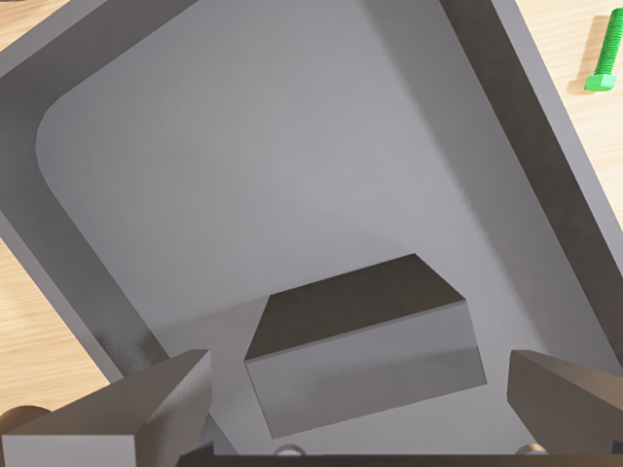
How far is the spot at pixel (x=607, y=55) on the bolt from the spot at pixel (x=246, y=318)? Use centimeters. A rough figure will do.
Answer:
I'd say 18 centimeters.
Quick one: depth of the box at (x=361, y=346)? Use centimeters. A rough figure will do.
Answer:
Depth: 11 centimeters.
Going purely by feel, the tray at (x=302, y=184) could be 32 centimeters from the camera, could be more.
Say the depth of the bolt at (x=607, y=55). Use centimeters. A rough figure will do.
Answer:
Its depth is about 14 centimeters.
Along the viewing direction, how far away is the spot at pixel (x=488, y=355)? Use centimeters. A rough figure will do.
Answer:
About 17 centimeters from the camera.
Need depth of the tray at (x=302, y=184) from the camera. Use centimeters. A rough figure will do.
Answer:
I'd say 16 centimeters.
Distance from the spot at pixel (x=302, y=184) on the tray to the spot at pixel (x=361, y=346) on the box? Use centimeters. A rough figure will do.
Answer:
Around 8 centimeters, point to point.
